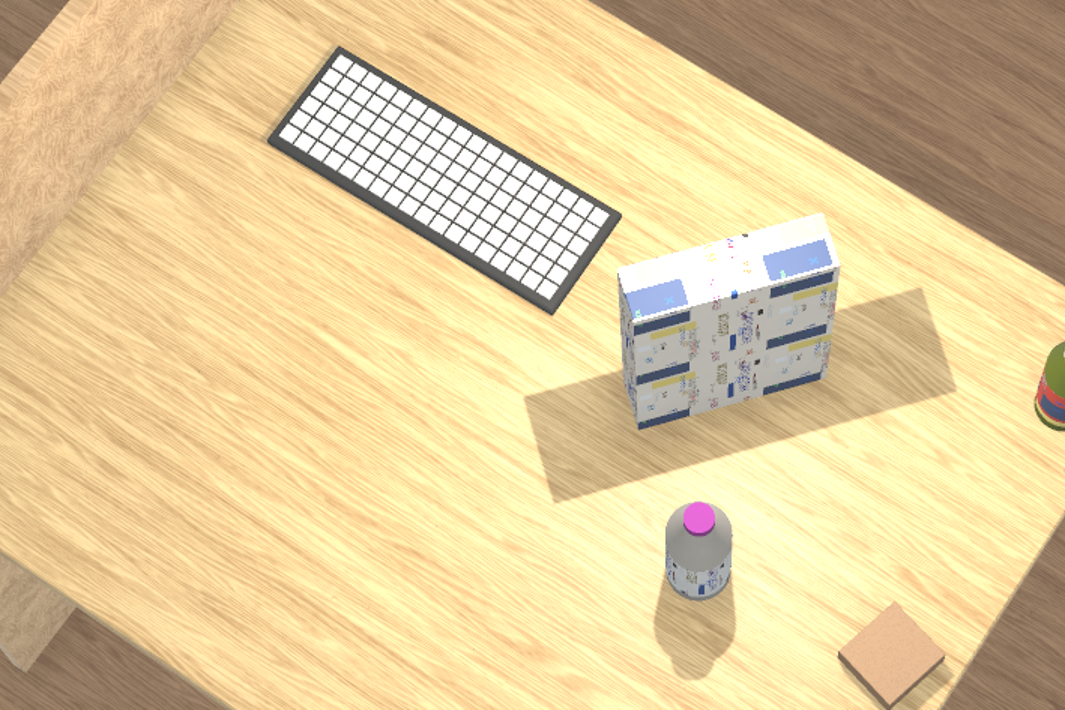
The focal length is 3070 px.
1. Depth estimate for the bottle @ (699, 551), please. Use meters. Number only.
2.9
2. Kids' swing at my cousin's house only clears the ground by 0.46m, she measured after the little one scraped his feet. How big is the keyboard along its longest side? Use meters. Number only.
0.35
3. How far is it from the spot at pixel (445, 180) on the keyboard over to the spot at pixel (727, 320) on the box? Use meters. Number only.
0.44
